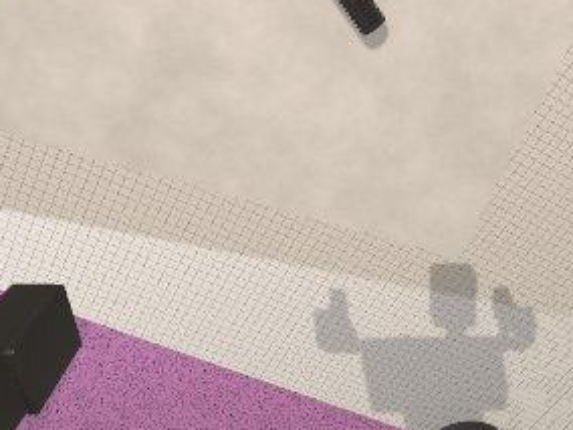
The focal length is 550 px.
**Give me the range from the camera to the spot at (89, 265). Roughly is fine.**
It's roughly 50 centimetres from the lens.

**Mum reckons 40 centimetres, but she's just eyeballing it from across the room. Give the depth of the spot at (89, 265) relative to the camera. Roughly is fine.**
50 centimetres, roughly.

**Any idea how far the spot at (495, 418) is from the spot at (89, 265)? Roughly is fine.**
About 42 centimetres, straight-line.

